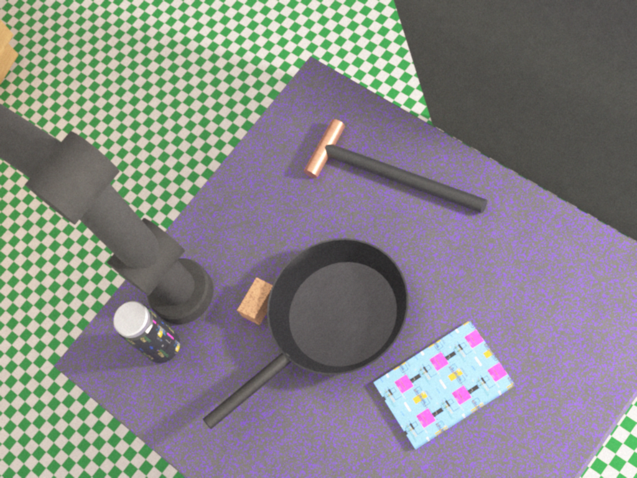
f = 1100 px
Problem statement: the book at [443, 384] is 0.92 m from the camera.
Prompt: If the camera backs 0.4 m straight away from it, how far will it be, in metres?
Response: 1.32 m

